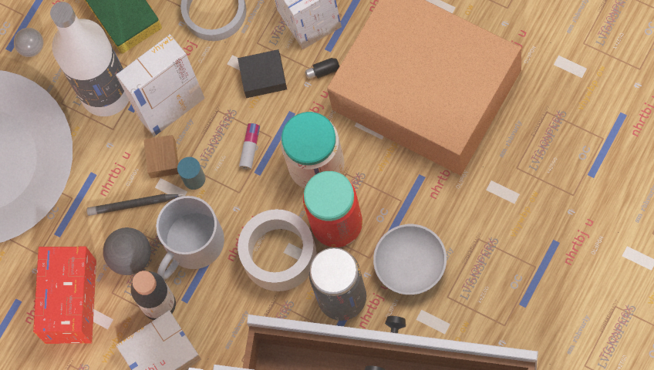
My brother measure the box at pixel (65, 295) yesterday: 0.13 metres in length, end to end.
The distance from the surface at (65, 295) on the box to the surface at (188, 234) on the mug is 0.19 metres.
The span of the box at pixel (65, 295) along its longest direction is 0.13 metres.
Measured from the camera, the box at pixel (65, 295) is 2.65 metres away.
